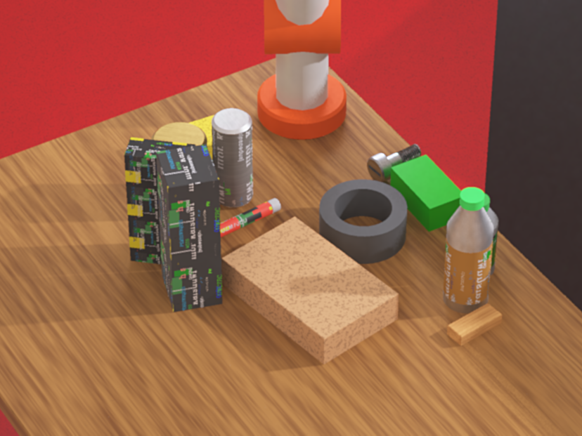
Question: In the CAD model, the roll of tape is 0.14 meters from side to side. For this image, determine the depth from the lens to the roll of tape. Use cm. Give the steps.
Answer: Real size = 14.0 cm (given)
Edge pixels: (319, 221), (405, 221)
Size in pixels = 405 - 319 = 86 px
Focal length ≈ 2360 px
Distance = focal length · real size / size in pixels = 2360 · 14.0 / 86 = 384.2 cm
